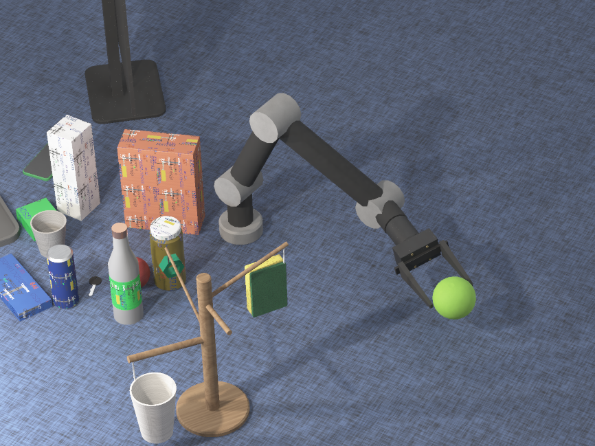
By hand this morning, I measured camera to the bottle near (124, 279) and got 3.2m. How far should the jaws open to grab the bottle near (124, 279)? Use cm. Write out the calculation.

Depth: about 320.0 cm (as stated)
Edge pixels: (109, 275), (139, 272)
Span in the image = sqrt((139 - 109)^2 + (275 - 272)^2) = 30 px
Focal length: about 1870 px
True span = depth * span in the image / focal length = 320.0 * 30 / 1870 = 5.1 cm
